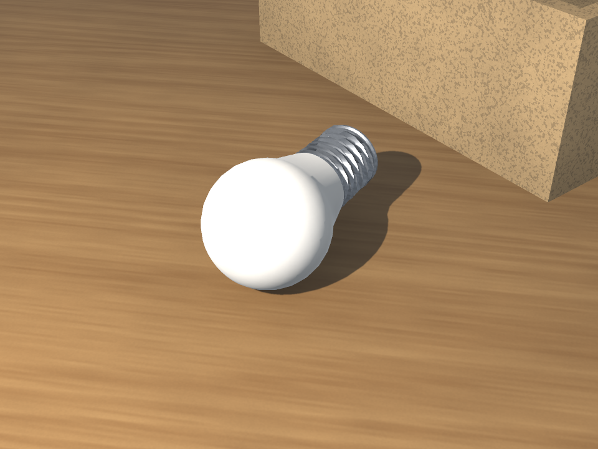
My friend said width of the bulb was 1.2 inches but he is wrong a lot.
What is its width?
1.5 inches
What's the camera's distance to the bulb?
9.9 inches
